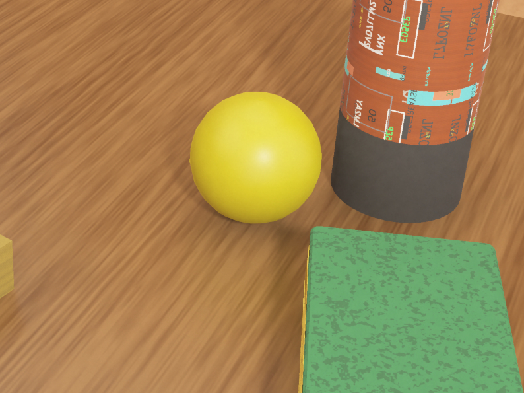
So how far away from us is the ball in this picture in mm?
Roughly 460 millimetres.
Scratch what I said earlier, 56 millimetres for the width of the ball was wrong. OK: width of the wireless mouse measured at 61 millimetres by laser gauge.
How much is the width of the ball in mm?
55 millimetres
